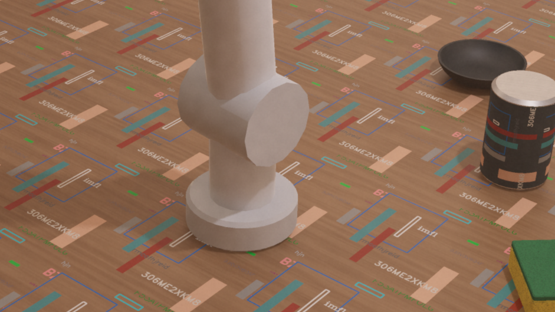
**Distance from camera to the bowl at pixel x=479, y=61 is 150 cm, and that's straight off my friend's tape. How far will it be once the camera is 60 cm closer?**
It works out to 90 cm.

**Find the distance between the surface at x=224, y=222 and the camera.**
114.1 cm from the camera.

